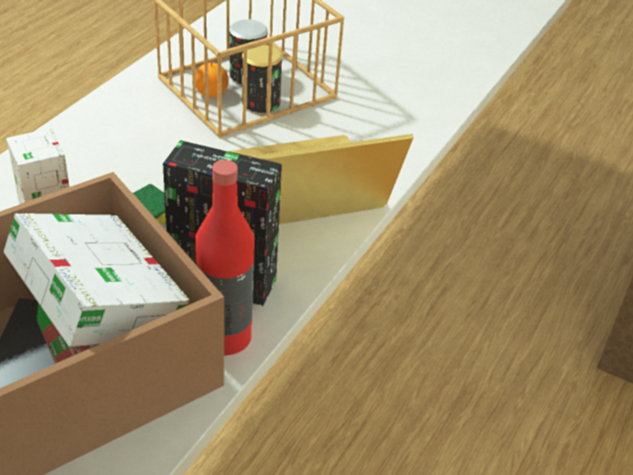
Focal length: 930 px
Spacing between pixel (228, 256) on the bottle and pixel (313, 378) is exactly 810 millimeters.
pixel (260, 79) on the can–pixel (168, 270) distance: 423 millimeters.
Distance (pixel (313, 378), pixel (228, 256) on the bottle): 810 millimeters.
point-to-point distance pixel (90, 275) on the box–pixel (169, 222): 164 millimeters.
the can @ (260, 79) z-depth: 1259 millimeters.
